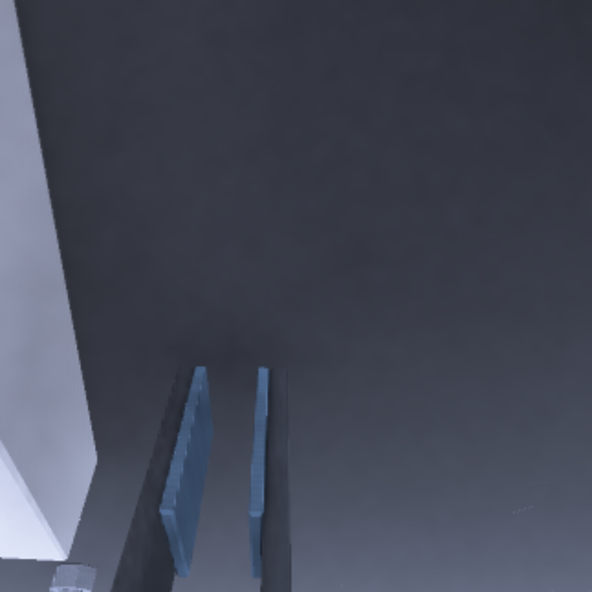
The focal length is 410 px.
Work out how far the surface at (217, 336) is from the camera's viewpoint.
9.6 cm.
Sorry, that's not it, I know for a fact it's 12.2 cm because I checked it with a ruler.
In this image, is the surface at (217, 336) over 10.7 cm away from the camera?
Yes.
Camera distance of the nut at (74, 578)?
33.9 cm.
